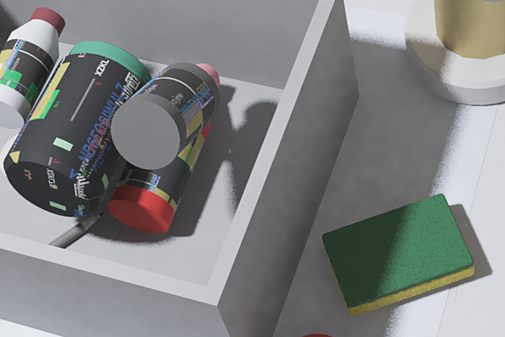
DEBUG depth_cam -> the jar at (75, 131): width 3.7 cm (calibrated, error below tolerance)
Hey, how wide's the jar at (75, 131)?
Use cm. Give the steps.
Physical span = 3.7 cm (your figure)
Answer: 3.7 cm
